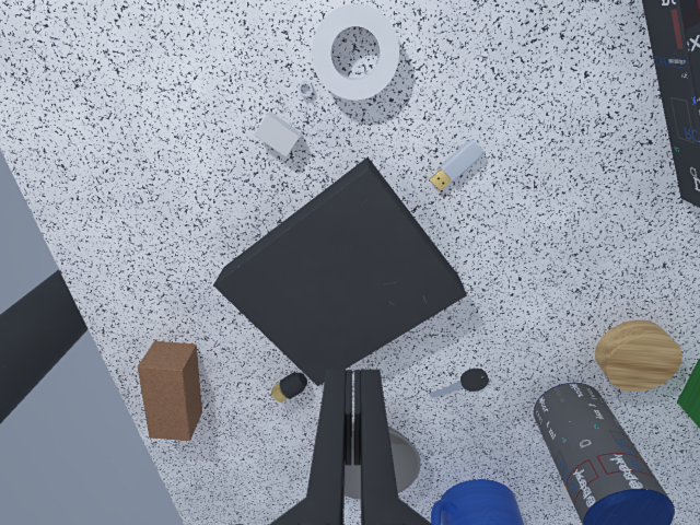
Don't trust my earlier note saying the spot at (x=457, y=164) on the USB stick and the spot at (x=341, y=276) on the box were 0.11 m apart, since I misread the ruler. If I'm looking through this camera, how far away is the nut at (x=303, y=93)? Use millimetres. approx. 319 mm
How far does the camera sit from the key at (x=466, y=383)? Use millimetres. approx. 435 mm
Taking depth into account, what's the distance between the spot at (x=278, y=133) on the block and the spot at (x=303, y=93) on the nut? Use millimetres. approx. 33 mm
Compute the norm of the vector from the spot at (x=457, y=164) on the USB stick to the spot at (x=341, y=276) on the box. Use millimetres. approx. 121 mm
